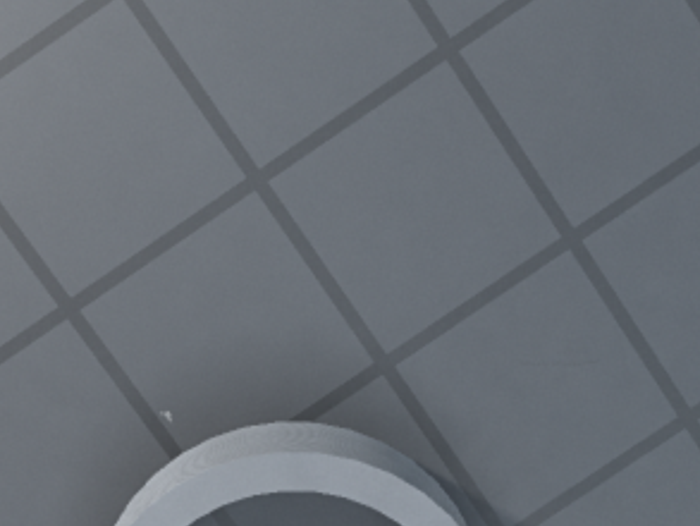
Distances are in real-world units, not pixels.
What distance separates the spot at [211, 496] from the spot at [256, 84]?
0.09 m
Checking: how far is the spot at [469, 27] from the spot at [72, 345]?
0.114 m
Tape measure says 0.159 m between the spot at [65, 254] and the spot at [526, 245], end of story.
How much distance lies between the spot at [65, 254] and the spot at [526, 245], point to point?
0.159 m
